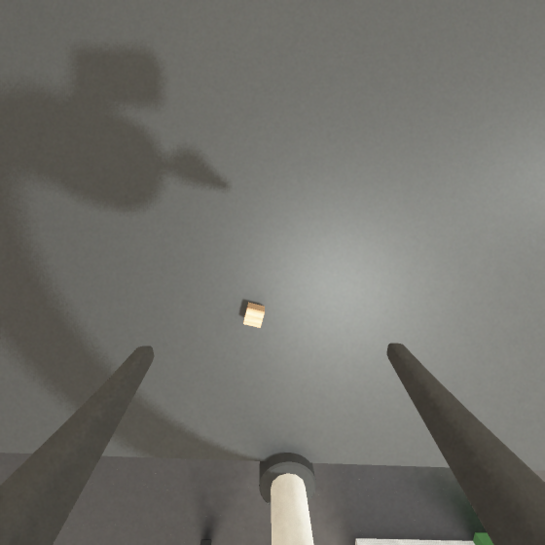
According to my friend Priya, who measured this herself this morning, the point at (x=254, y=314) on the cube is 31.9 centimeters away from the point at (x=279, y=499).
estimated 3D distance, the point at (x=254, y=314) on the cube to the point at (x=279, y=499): 31.9 centimeters.
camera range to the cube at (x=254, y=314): 43.9 centimeters.
